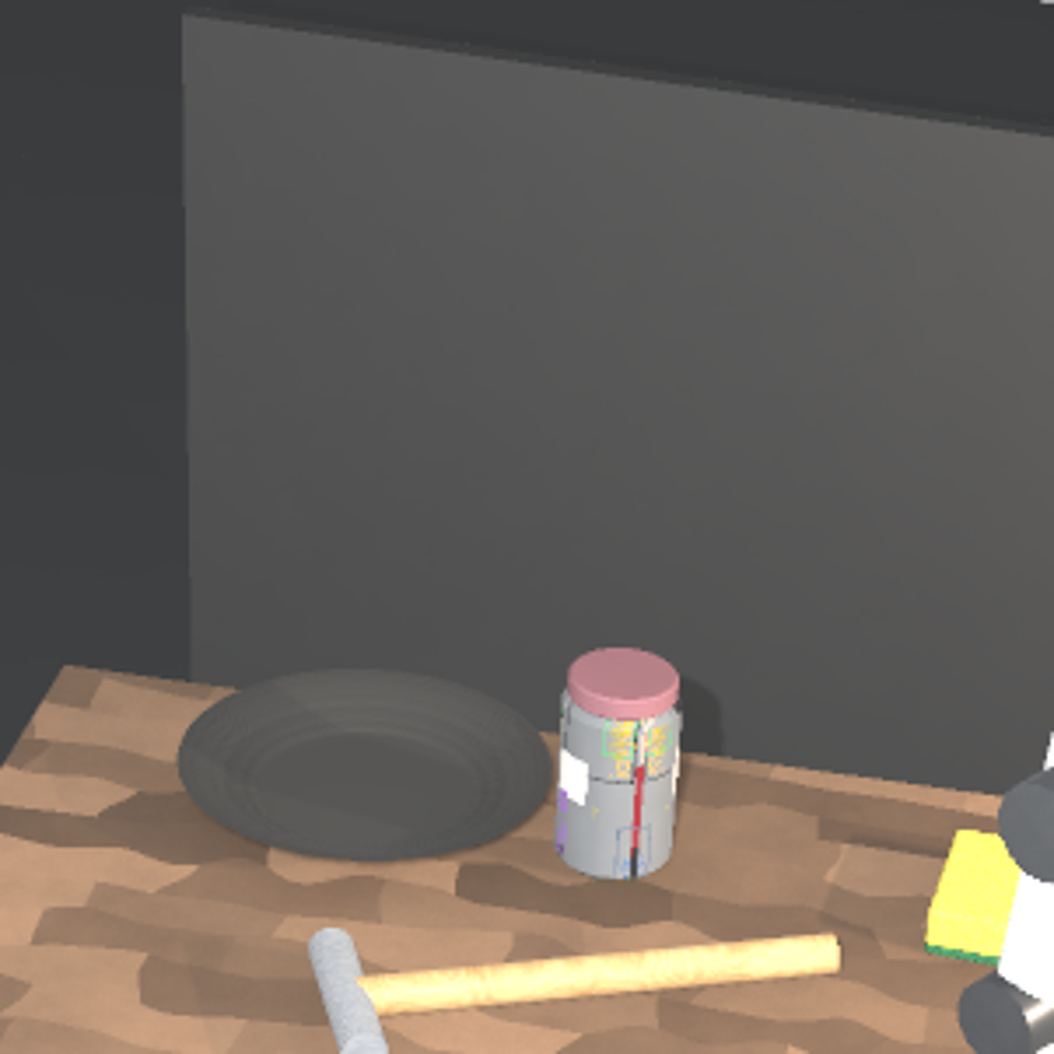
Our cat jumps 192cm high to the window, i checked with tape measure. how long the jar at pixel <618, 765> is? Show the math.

Distance ≈ 221.1 cm
Opposite edges: (612, 880), (624, 649)
Apparent size = √((624 - 612)² + (880 - 649)²) = 231 px
Focal length ≈ 3570 px
True size = distance · apparent size / focal length = 221.1 · 231 / 3570 = 14.3 cm
